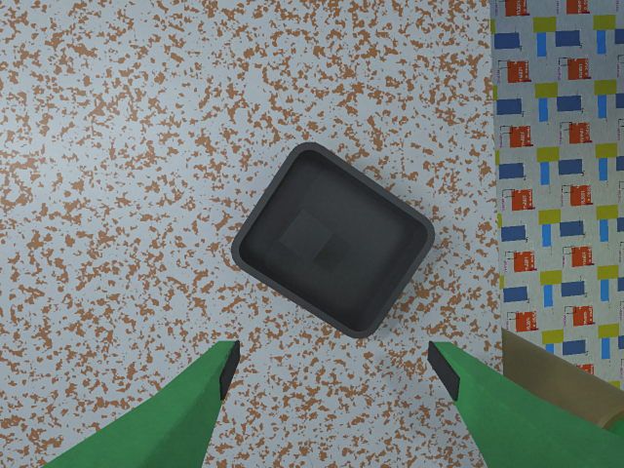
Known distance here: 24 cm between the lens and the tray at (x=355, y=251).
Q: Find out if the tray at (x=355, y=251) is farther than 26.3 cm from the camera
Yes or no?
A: No
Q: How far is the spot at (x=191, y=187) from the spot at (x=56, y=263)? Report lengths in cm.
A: 12.1
